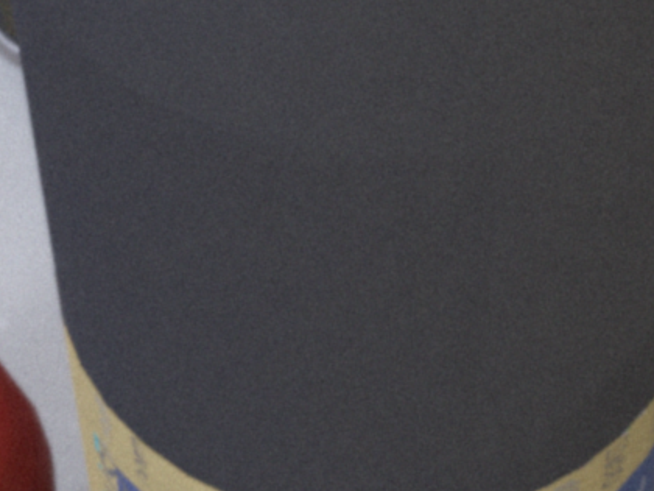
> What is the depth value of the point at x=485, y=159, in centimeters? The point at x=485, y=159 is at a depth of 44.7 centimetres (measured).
Depth: 44.7 centimetres.
